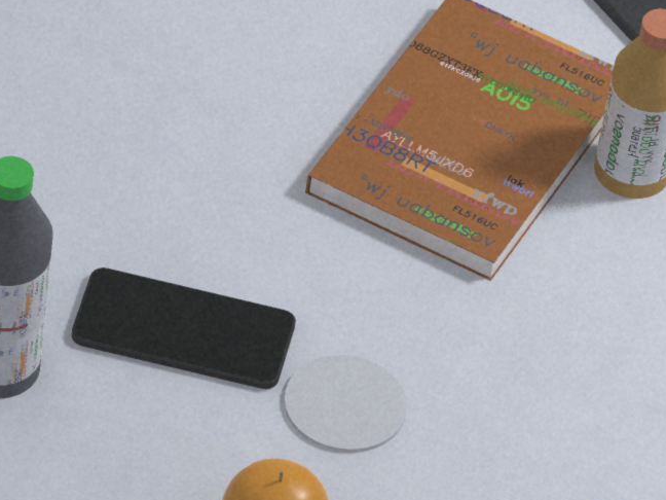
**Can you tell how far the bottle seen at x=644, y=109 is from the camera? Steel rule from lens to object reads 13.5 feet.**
13.5 feet

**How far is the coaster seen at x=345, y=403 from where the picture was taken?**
about 13.2 feet

